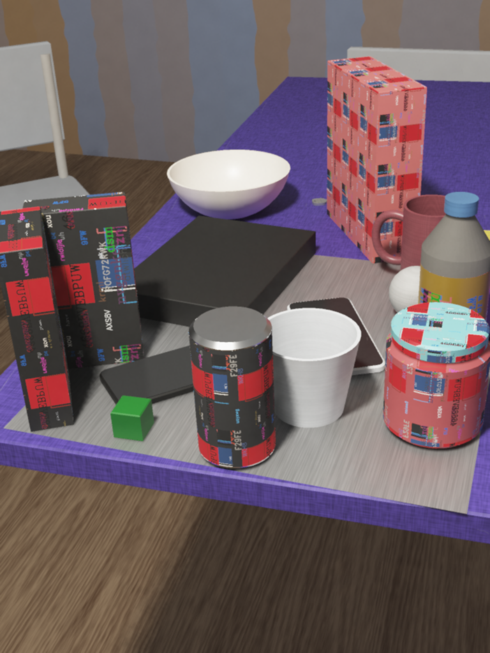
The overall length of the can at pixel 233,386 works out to 13.3 centimeters.
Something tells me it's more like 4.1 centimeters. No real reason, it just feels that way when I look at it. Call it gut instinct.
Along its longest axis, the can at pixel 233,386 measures 13.3 centimeters.
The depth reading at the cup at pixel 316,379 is 72.4 centimeters.
